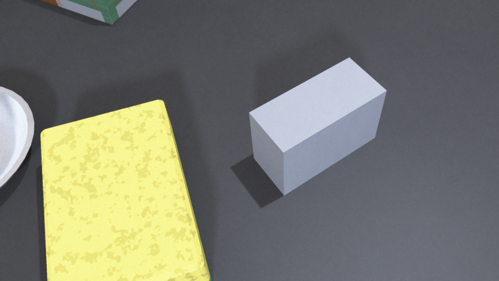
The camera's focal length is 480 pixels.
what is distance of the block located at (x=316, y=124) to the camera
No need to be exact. approx. 20 centimetres
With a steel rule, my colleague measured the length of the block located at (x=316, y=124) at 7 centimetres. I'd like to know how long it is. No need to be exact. 7 centimetres
